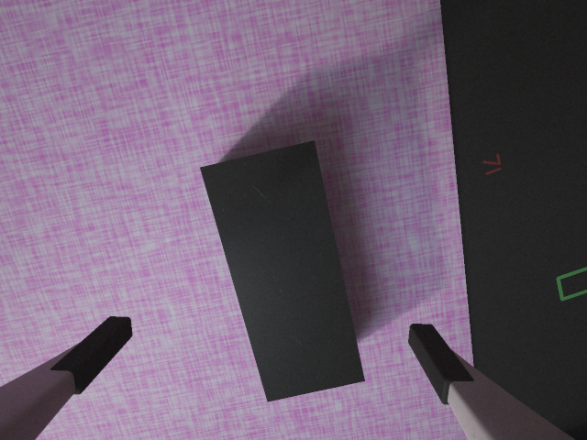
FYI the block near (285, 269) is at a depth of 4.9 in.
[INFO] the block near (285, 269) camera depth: 4.9 in
